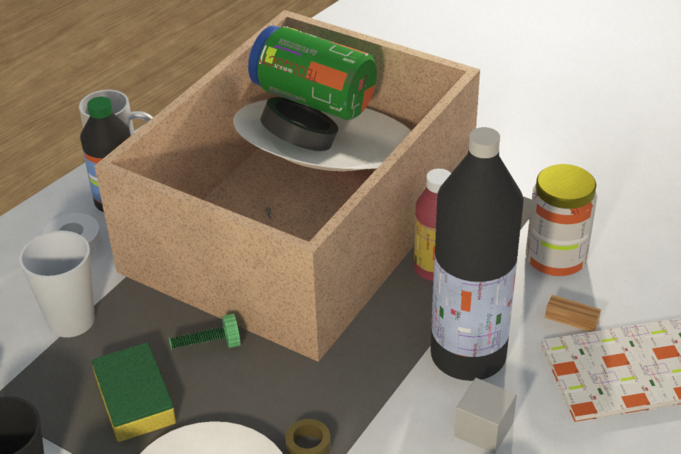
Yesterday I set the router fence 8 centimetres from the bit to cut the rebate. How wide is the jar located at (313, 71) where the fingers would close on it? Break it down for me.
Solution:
Distance ~ 146.0 cm
Edge pixels: (301, 103), (322, 39)
Apparent span = sqrt((322 - 301)**2 + (103 - 39)**2) = 67 px
Focal length ~ 1150 px
Actual span = distance * apparent span / focal length = 146.0 * 67 / 1150 = 8.5 cm
